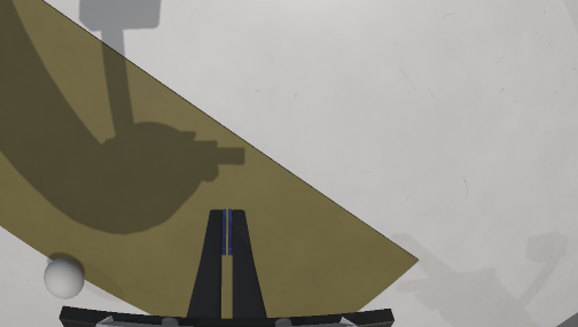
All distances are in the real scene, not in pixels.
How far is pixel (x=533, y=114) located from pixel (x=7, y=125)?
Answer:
approx. 47 centimetres
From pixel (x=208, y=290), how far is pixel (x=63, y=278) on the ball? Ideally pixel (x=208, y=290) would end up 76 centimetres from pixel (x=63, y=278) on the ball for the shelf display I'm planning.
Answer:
approx. 25 centimetres
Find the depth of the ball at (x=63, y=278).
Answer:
approx. 29 centimetres
